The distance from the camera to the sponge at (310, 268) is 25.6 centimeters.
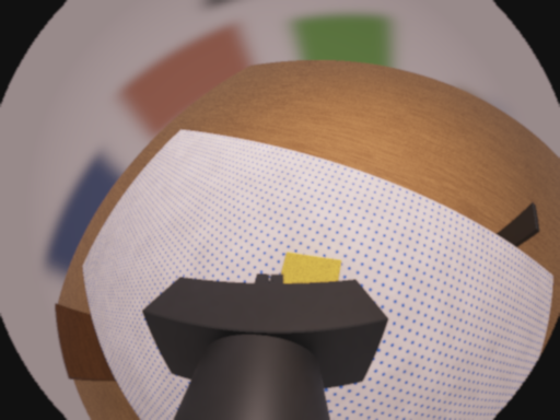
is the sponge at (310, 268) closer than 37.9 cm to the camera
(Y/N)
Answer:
Y
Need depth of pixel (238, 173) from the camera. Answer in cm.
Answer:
43.5
